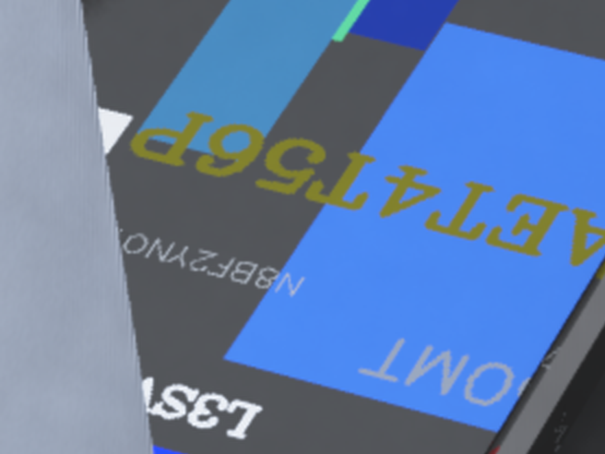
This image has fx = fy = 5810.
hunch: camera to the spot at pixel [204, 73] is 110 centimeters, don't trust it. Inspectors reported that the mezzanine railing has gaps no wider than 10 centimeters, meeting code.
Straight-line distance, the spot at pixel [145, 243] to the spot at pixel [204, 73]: 3 centimeters.
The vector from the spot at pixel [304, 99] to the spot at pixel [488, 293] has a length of 5 centimeters.
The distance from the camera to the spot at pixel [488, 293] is 77 centimeters.
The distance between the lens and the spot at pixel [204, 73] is 81 centimeters.
